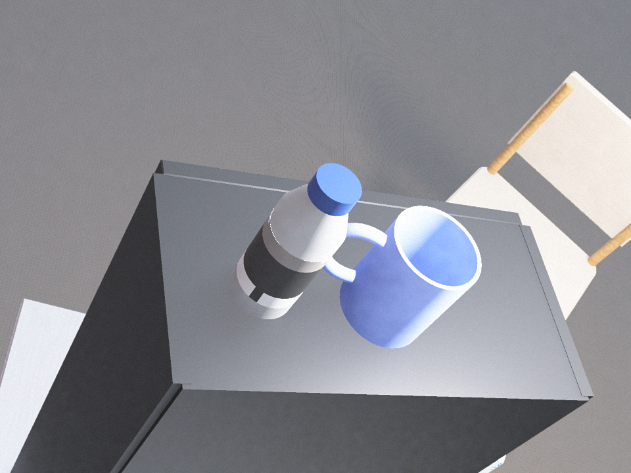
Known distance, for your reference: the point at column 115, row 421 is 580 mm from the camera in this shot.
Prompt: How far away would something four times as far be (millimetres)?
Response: That comes to 2320 mm.

